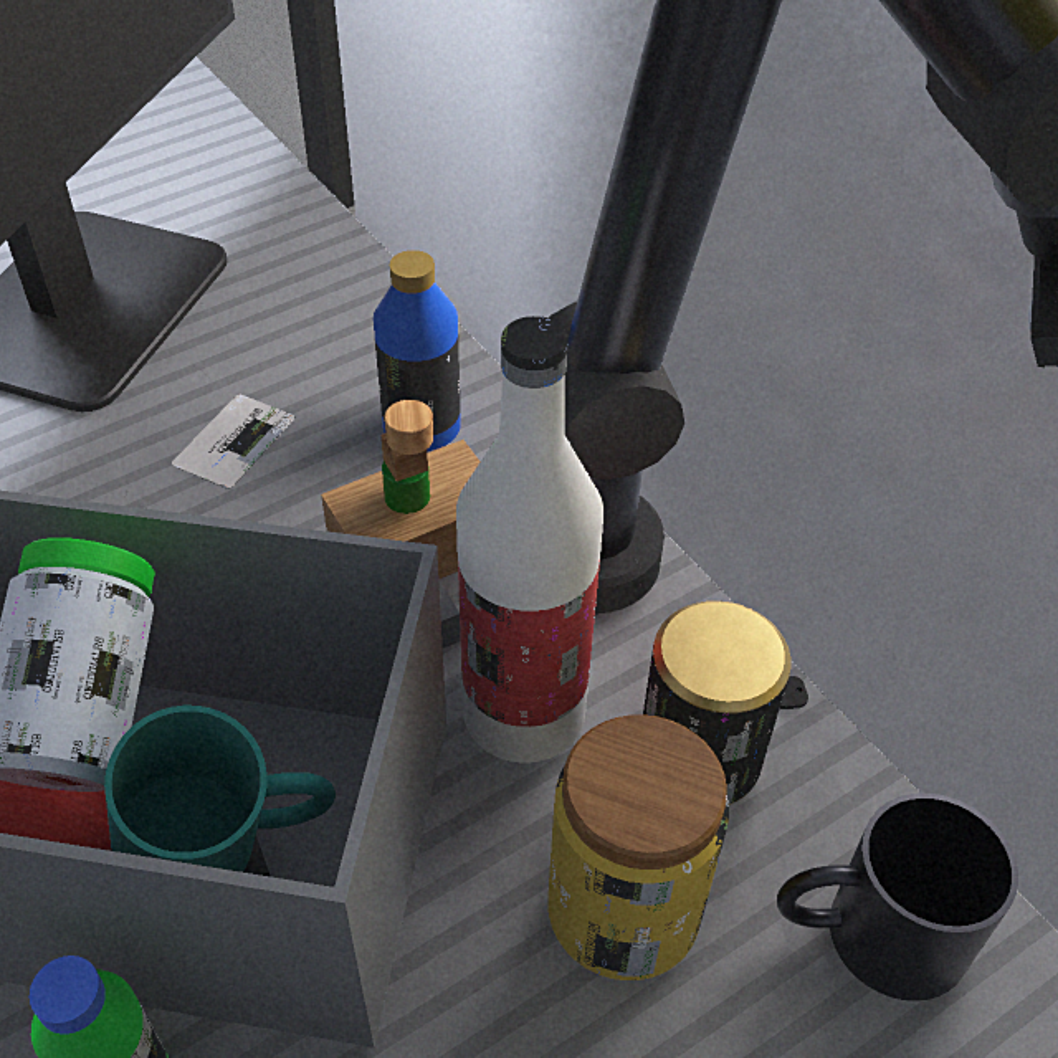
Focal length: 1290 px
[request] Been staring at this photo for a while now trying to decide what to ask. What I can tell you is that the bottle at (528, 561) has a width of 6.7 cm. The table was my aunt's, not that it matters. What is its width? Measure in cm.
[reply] 6.7 cm
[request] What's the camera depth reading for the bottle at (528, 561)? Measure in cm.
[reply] 59.1 cm
